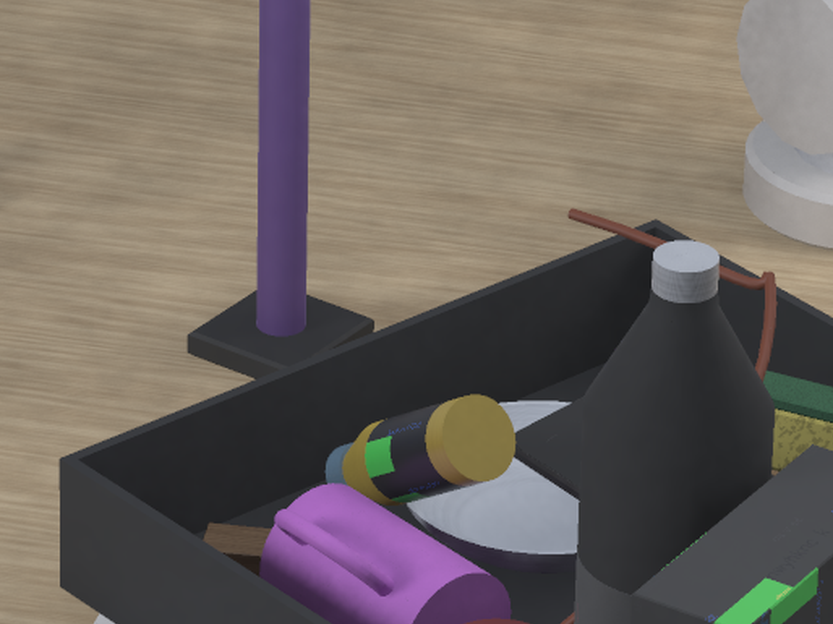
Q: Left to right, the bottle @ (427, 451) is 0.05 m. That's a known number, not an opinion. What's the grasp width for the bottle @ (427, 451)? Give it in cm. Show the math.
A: Physical span ~ 5.0 cm (your figure)
Answer: 5.0 cm
